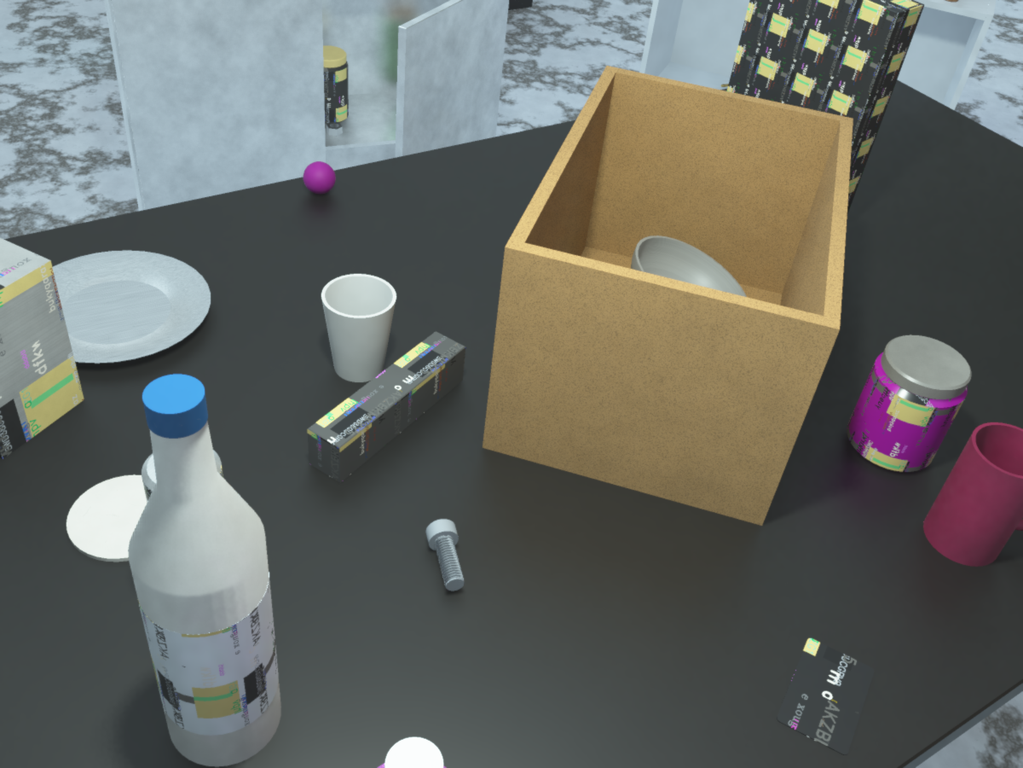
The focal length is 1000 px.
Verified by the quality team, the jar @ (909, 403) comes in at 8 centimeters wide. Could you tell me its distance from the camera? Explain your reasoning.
Actual span ≈ 8.0 cm (from the question)
Edges: (866, 382), (950, 424)
Span in pixels = √((950 - 866)² + (424 - 382)²) = 94 px
Depth = focal length · actual span / span in pixels = 1000 · 8.0 / 94 = 85.1 cm
